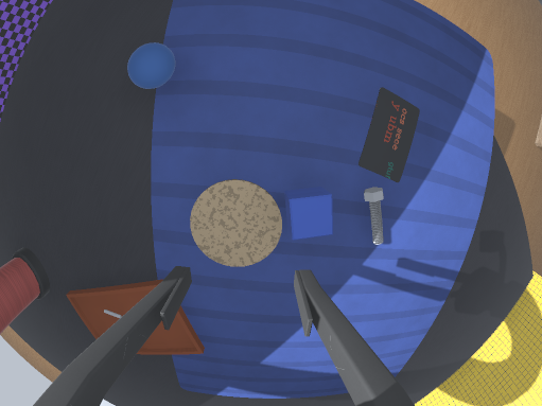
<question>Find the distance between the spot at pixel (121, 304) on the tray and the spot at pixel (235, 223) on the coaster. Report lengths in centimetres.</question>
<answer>Roughly 19.9 centimetres.</answer>
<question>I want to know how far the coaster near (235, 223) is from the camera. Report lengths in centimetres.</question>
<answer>Close to 21.3 centimetres.</answer>
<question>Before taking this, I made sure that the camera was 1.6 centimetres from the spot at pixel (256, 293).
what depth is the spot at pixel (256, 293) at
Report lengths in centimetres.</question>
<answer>About 24 centimetres, going by the photo. Is 1.6 centimetres a typo?</answer>
